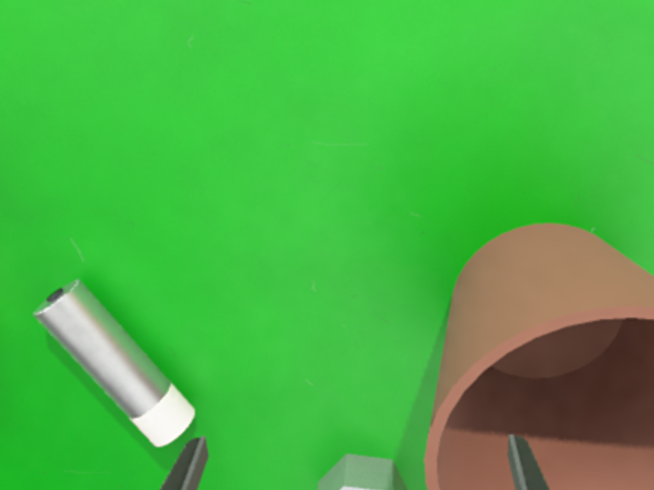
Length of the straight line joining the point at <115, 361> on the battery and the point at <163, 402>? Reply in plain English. Straight-line distance, the point at <115, 361> on the battery to the point at <163, 402>: 23 mm.
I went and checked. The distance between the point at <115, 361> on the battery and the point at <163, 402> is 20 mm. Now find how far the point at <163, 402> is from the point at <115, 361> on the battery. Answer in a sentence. Between the point at <115, 361> on the battery and the point at <163, 402>, the distance is 20 mm.
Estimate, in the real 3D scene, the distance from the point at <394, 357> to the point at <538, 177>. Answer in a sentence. The direct distance between the point at <394, 357> and the point at <538, 177> works out to 73 mm.
